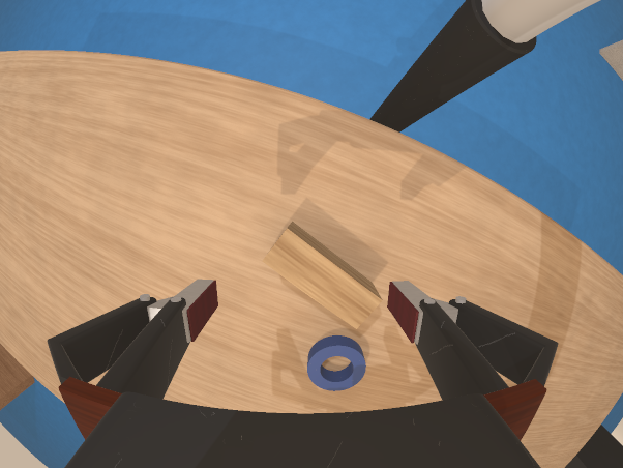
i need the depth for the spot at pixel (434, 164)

Around 234 millimetres.

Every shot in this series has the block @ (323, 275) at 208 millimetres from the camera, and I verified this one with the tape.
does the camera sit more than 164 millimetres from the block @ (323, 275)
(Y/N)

Y.

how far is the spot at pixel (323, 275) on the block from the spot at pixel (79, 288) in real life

I get 302 millimetres.

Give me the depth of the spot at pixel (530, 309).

256 millimetres.

